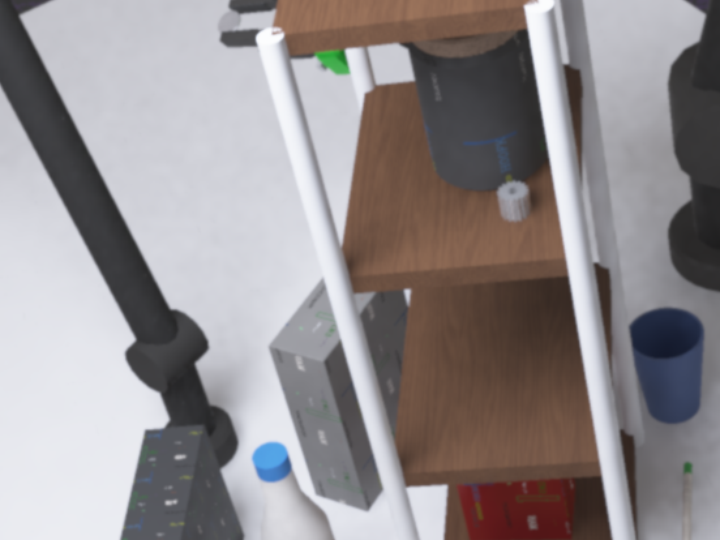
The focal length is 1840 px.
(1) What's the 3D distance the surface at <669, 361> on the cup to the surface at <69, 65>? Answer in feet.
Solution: About 3 feet.
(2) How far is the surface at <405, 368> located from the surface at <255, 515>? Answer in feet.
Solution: About 1 foot.
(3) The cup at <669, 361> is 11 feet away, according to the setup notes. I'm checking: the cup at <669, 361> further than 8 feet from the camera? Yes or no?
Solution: Yes.
